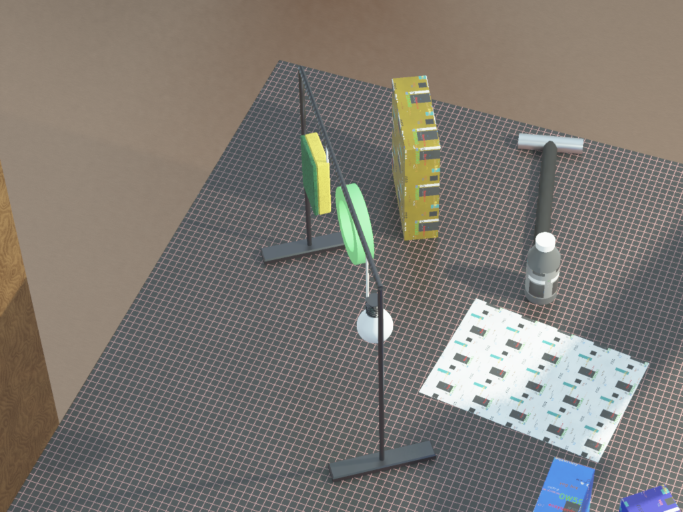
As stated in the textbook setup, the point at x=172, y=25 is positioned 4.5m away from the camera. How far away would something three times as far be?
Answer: 13.5m
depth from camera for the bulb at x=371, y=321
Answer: 2.61m
